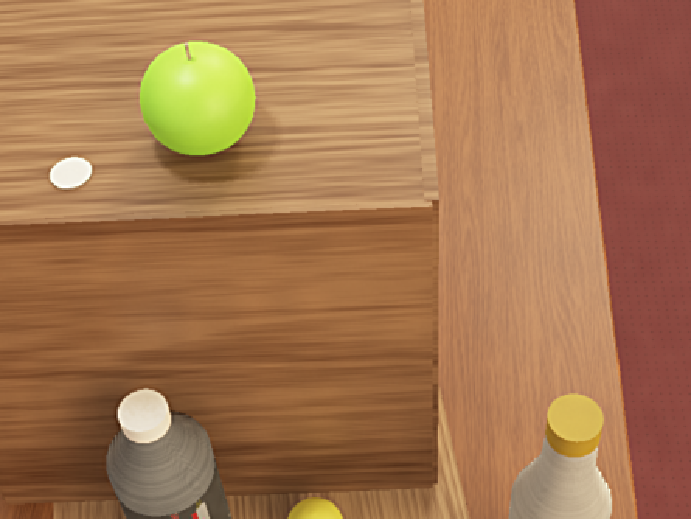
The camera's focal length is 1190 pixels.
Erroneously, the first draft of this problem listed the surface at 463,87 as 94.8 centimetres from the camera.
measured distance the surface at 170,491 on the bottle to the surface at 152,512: 2.2 centimetres.
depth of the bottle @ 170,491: 73.9 centimetres.
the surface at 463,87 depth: 114.3 centimetres.
